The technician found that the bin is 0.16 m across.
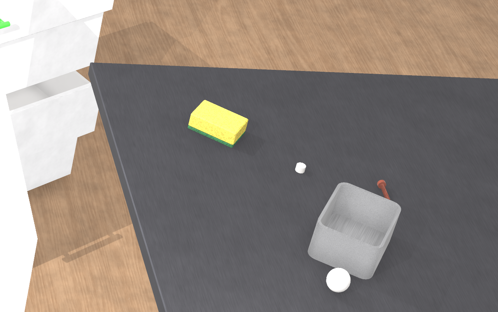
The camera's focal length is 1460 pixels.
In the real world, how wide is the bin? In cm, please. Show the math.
Actual size = 16.0 cm (from the question)
There's nothing to calculate: the width is 16.0 cm.
